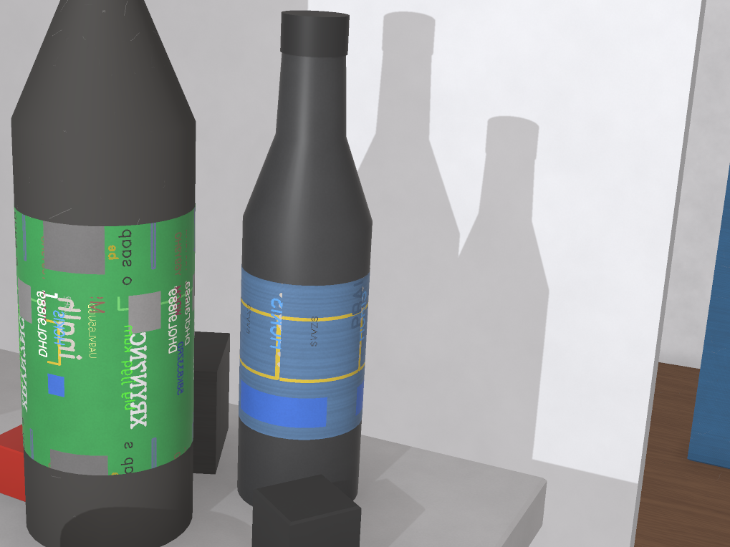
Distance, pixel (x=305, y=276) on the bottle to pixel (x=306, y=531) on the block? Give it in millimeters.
about 111 millimeters
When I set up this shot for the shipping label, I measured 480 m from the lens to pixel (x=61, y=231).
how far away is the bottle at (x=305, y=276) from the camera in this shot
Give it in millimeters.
about 529 millimeters
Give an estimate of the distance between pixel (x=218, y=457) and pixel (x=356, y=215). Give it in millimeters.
about 160 millimeters
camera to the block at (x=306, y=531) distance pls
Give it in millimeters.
about 494 millimeters
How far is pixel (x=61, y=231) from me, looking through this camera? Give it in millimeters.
About 478 millimeters, going by the photo. Is 480 m a typo?
